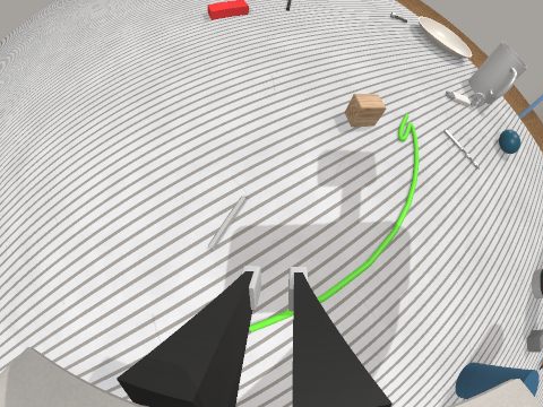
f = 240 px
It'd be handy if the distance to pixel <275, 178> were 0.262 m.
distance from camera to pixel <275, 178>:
0.203 m.
